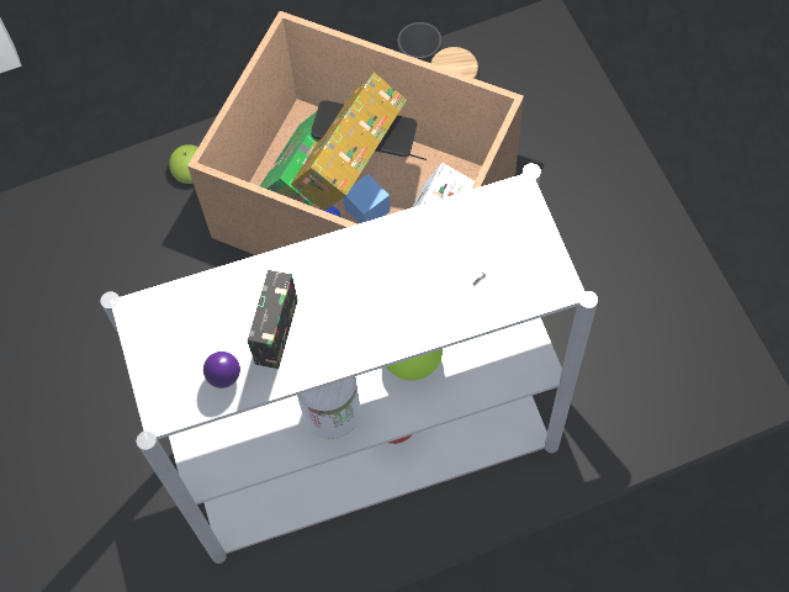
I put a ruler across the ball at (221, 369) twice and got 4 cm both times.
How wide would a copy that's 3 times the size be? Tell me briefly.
That comes to 12 cm.

